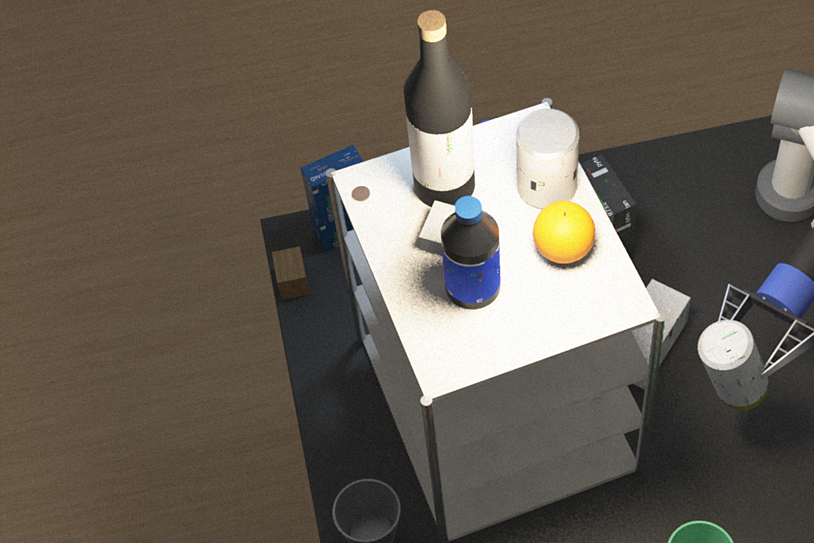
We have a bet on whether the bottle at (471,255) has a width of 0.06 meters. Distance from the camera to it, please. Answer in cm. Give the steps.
Real size ≈ 6.4 cm
Endpoints: (442, 253), (499, 251)
Size in pixels = √((499 − 442)² + (253 − 251)²) = 57 px
Focal length ≈ 1550 px
Depth = focal length × real size ÷ size in pixels = 1550 × 6.4 ÷ 57 = 174.0 cm
